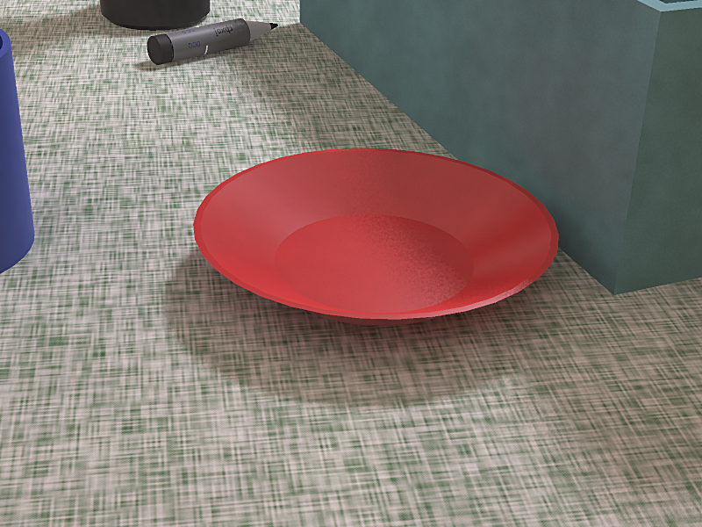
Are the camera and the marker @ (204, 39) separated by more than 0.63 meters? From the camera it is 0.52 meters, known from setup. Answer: No.
